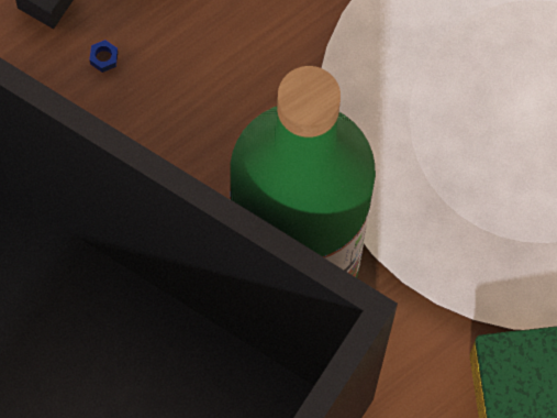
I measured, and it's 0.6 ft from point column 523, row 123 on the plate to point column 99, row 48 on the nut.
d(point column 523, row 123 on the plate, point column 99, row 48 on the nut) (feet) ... 0.6
